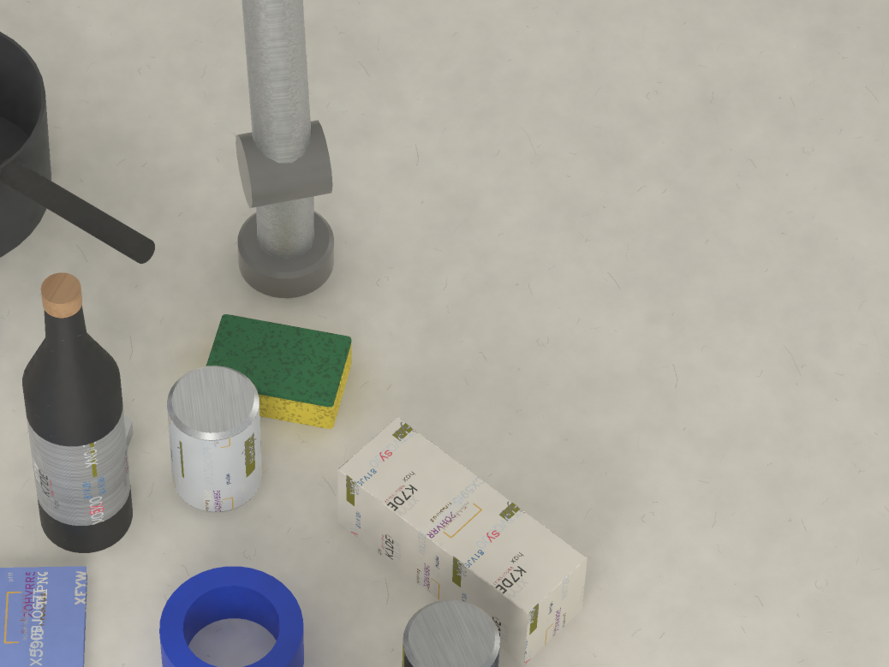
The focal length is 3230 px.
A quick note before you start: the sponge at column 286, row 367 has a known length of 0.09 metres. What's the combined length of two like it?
0.18 metres

